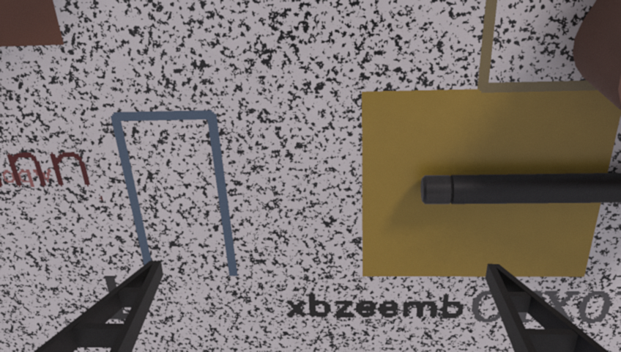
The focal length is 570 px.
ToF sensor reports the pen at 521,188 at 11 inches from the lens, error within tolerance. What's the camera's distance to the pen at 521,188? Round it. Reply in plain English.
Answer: The answer is 11 inches.
